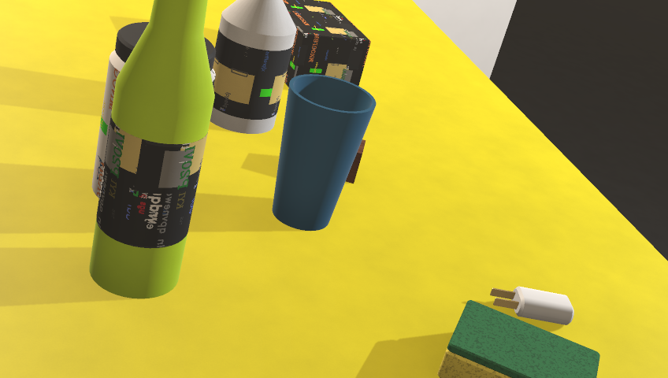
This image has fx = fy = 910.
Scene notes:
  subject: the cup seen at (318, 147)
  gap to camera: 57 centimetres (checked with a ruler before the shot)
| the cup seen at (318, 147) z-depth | 57 centimetres |
